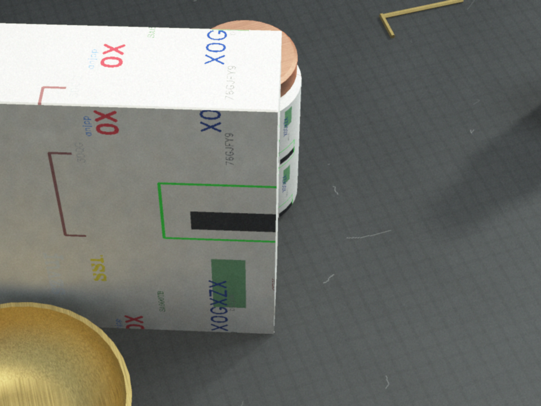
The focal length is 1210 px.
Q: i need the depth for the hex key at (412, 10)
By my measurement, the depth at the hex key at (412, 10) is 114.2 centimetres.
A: 114.2 centimetres.
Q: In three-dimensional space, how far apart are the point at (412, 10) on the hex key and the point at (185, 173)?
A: 44.3 centimetres.
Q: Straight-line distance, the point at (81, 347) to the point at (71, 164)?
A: 16.4 centimetres.
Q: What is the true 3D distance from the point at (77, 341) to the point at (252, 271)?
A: 13.9 centimetres.
